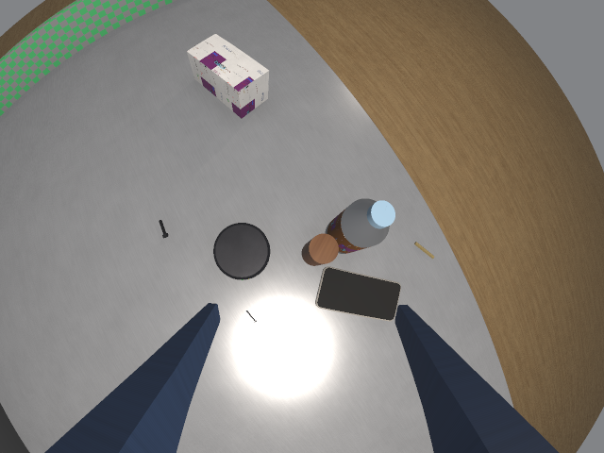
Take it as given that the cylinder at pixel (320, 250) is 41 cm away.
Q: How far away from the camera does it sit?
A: 41 cm
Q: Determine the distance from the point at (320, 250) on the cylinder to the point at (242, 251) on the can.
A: 13 cm
